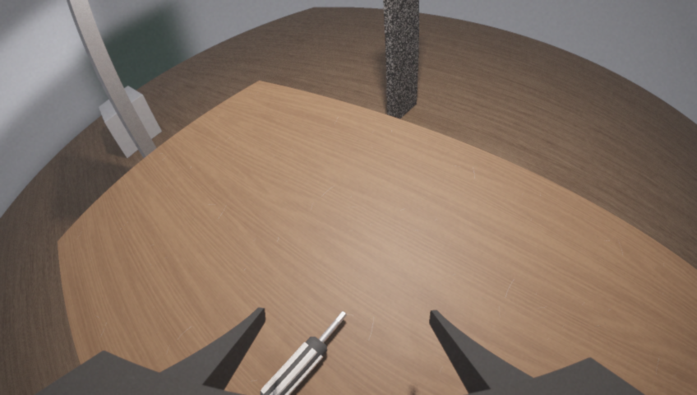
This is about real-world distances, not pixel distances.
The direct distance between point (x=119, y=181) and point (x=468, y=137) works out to 61.7 inches.
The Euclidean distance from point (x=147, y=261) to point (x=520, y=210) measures 19.4 inches.
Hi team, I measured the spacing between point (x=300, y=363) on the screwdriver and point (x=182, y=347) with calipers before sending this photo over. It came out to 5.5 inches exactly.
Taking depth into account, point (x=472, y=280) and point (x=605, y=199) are 59.2 inches apart.
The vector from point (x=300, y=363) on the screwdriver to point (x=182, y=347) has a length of 5.5 inches.
